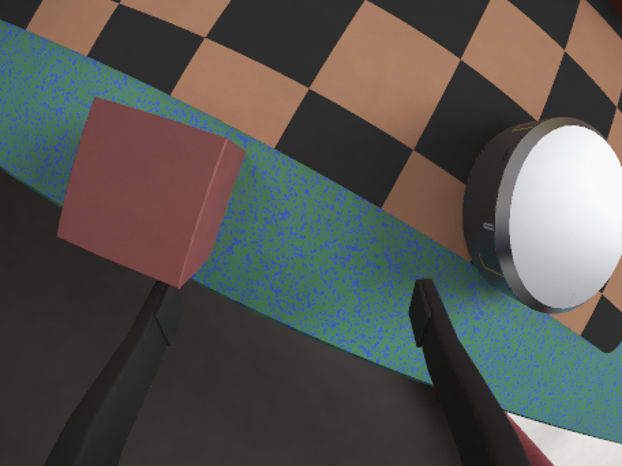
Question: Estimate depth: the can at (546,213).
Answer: 11.7 cm.

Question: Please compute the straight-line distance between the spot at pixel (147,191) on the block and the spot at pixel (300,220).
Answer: 6.7 cm.

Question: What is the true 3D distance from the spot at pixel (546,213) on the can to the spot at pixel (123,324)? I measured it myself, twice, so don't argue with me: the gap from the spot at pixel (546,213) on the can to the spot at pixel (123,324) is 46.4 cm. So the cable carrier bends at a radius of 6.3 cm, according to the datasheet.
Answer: 46.4 cm.

